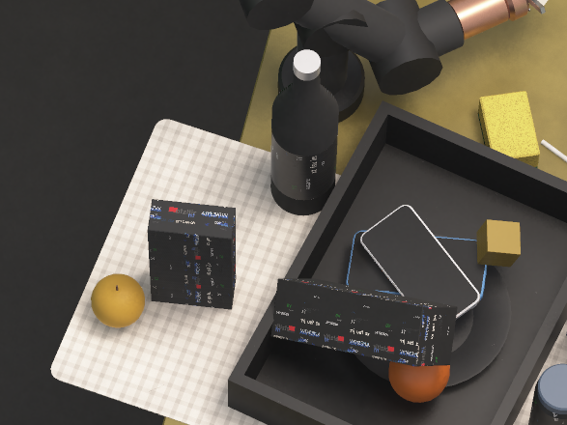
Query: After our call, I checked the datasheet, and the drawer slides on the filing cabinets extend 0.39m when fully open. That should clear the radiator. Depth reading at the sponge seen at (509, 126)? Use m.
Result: 4.12m.
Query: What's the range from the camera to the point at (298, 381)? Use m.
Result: 4m.
